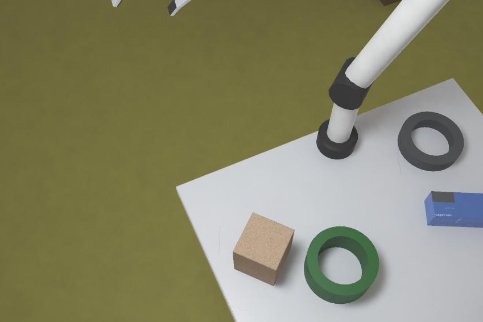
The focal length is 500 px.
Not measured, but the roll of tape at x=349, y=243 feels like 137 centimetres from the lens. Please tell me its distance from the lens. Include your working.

Physical size ≈ 10.6 cm
Edge pixels: (310, 244), (370, 285)
Apparent size = √((370 - 310)² + (285 - 244)²) = 73 px
Depth = focal length × physical size / apparent size = 500 × 10.6 / 73 = 72.6 cm
